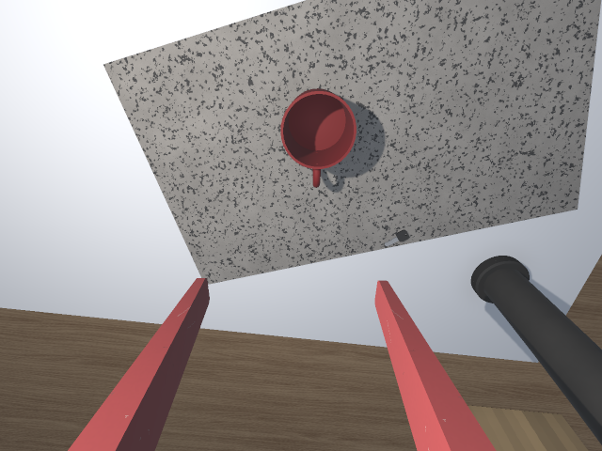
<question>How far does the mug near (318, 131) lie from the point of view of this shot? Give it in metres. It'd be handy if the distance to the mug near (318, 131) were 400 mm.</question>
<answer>0.466 metres, roughly.</answer>
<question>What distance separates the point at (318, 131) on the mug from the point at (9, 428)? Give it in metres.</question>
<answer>That's roughly 2.676 metres.</answer>
